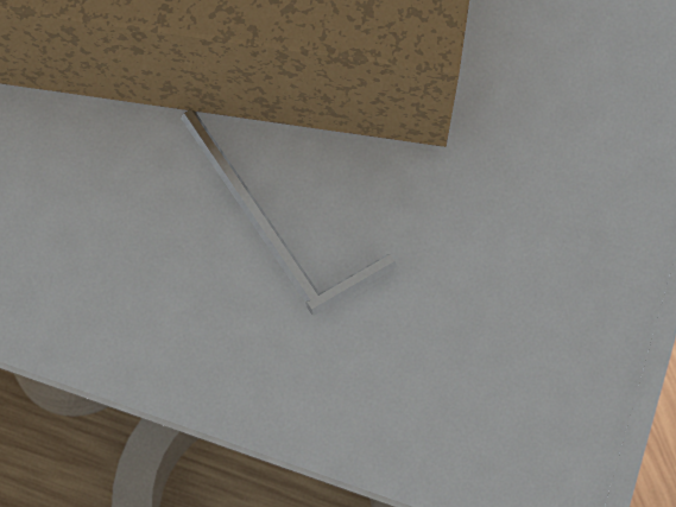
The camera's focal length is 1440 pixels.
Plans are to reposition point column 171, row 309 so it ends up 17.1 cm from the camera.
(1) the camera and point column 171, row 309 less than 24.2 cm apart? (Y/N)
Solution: N
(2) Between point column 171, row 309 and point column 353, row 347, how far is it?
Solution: Somewhere around 4.9 cm.
